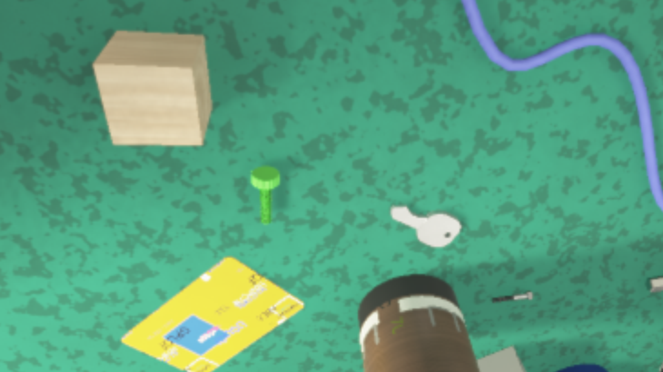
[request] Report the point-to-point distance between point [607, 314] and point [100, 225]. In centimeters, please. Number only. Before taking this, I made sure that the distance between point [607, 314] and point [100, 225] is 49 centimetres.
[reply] 49
